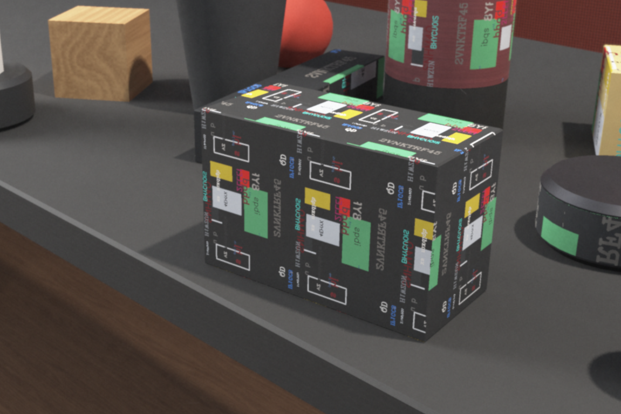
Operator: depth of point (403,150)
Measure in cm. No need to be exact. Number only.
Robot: 38
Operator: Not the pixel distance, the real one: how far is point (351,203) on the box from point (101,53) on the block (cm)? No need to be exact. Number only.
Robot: 38
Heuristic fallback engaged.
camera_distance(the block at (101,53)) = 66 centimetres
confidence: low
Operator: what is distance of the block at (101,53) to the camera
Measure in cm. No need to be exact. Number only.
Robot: 71
